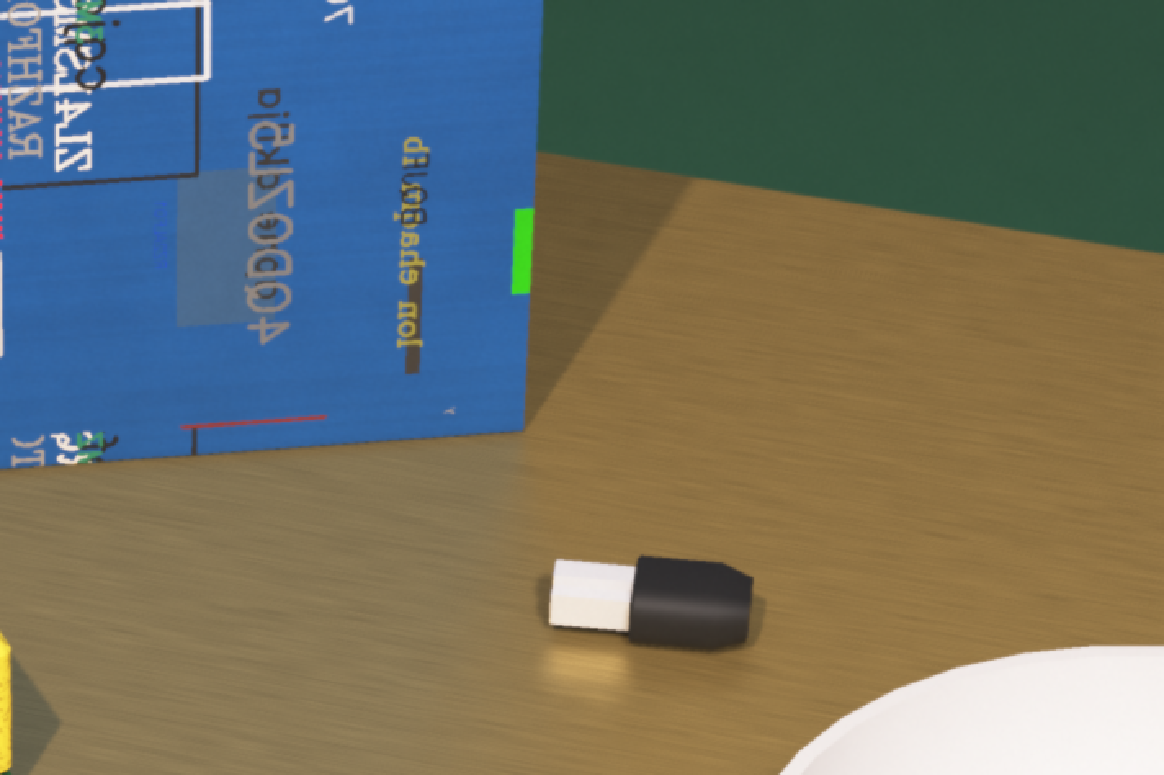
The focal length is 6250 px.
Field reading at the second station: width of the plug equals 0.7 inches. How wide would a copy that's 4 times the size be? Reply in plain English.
That would be 2.8 inches.

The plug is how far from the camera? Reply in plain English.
The distance between the lens and the plug is 47.4 inches.

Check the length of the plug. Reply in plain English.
The true length of the plug, not its pixel size, is 1.5 inches.

